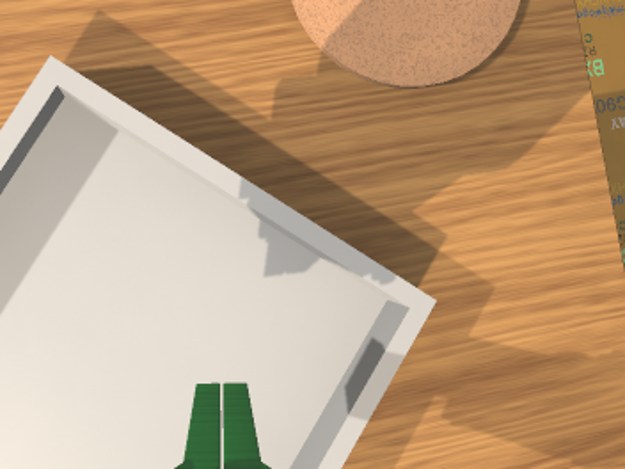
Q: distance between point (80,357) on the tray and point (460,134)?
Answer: About 0.159 m
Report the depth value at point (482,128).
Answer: About 0.245 m
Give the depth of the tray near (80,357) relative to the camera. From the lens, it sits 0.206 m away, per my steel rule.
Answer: 0.206 m
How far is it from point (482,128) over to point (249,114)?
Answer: About 0.088 m
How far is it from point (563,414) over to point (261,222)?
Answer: About 0.136 m
